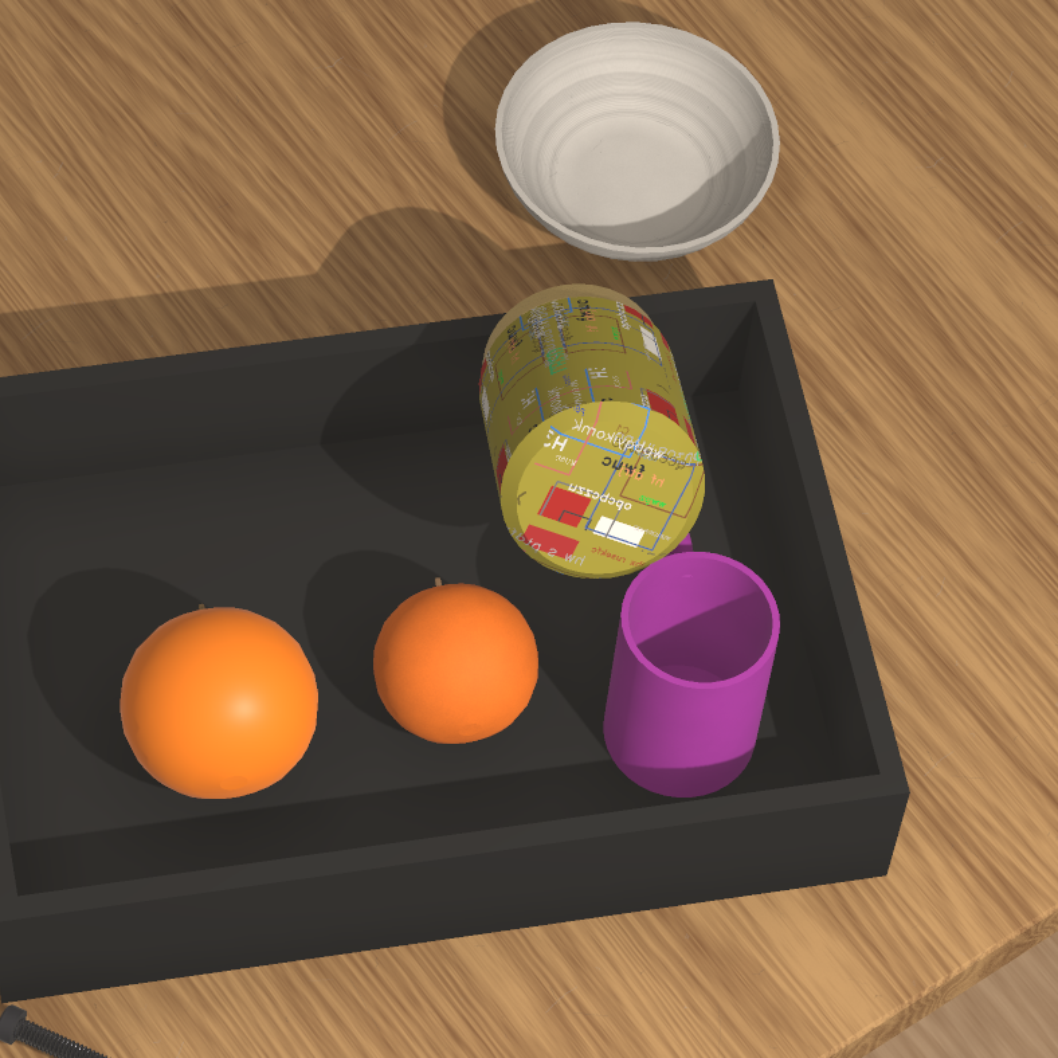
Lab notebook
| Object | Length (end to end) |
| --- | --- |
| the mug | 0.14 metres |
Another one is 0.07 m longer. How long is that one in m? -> 0.21 m
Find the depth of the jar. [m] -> 2.45 m
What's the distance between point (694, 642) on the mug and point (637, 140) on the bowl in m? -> 0.36 m
